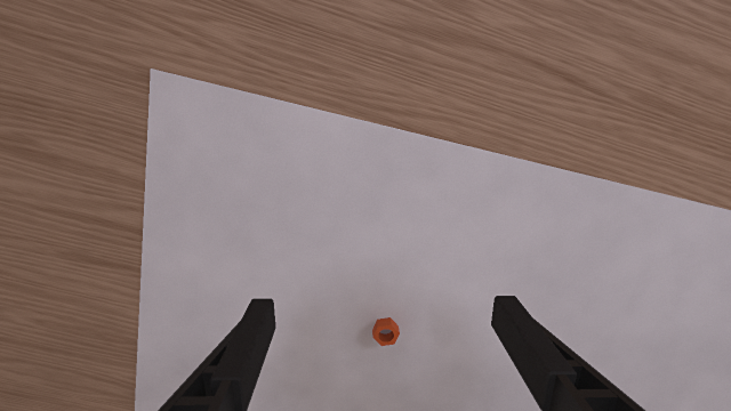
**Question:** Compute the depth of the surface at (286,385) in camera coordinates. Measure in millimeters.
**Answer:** approximately 261 millimeters

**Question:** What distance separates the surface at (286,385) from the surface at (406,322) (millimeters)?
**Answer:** approximately 103 millimeters

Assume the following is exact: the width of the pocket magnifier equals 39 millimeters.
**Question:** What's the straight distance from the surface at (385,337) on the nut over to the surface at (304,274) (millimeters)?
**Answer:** approximately 72 millimeters

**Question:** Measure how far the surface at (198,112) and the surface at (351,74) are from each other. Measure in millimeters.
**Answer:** approximately 89 millimeters

